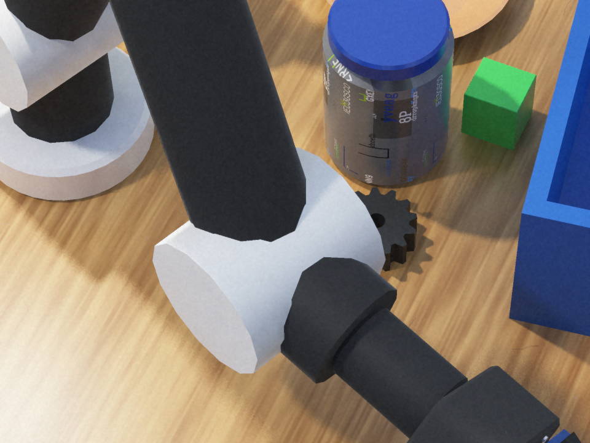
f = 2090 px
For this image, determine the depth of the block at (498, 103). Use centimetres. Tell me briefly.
About 140.9 cm from the camera.

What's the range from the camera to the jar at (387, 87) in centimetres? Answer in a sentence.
I'd say 133.4 cm.

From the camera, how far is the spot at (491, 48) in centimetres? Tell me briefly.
Close to 149.2 cm.

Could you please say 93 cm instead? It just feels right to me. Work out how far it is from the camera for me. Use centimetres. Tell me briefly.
Roughly 149.2 cm from the viewpoint.

